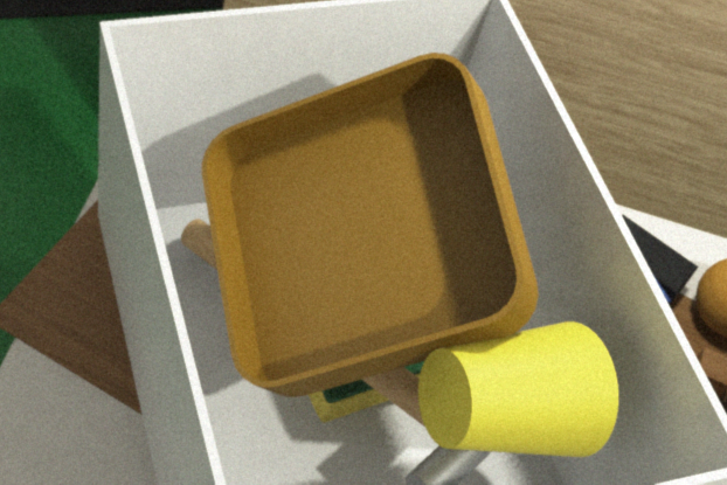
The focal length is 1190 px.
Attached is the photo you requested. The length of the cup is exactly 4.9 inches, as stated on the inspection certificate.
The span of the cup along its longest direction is 4.9 inches.
